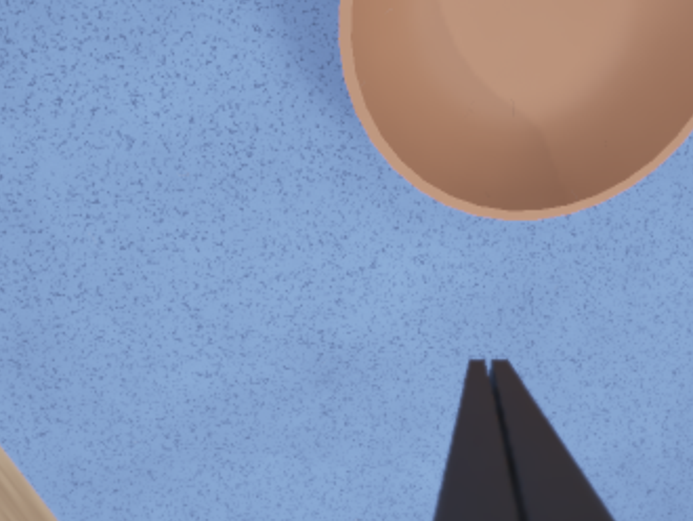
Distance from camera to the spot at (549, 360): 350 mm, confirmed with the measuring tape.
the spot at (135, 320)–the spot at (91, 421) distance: 54 mm
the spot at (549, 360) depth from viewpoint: 350 mm
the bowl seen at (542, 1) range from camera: 266 mm
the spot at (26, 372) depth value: 321 mm
